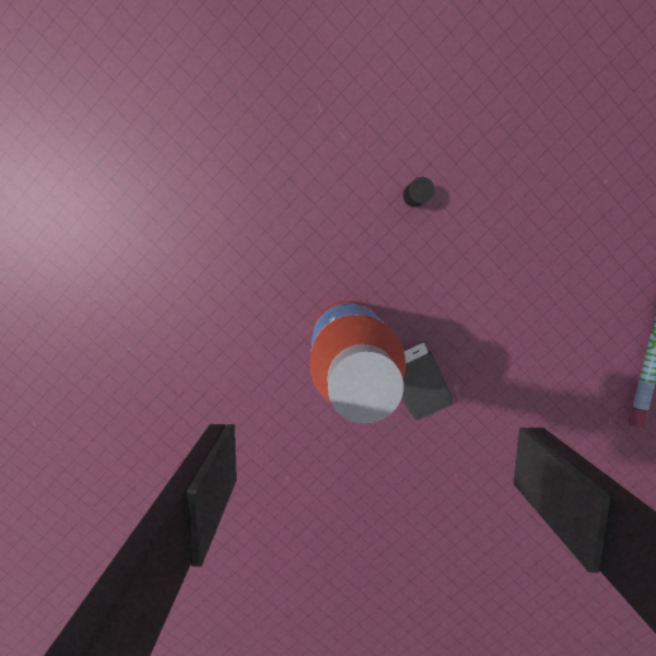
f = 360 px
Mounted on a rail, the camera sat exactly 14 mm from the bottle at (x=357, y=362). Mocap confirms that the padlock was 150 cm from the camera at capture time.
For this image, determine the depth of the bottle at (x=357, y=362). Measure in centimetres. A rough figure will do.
It looks closer to 14 cm, so I'd double-check that 14 mm.
